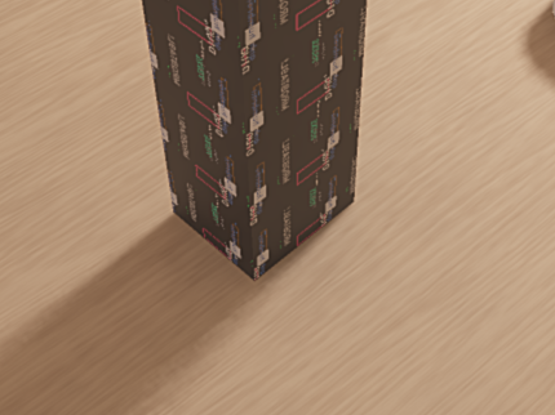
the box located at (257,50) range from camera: 16.7 in
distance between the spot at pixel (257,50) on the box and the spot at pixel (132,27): 10.8 in
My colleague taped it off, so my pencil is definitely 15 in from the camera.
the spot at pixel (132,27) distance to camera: 26.7 in
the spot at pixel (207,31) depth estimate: 16.9 in
